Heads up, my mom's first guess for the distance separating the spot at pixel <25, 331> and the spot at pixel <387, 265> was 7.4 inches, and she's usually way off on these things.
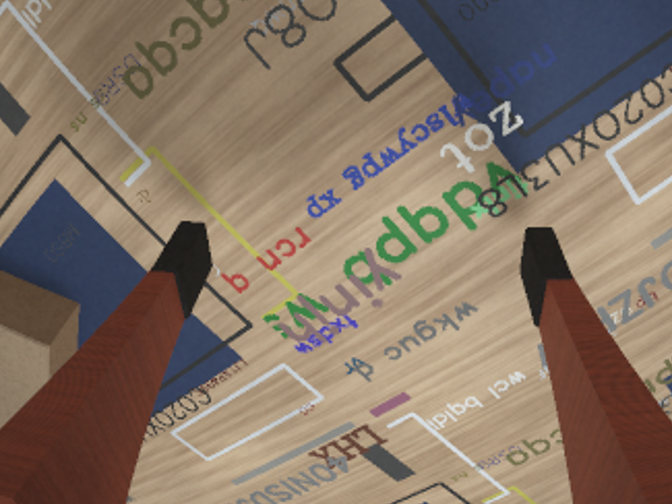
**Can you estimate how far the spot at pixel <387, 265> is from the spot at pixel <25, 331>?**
5 inches

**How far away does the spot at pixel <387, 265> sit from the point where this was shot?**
7.4 inches

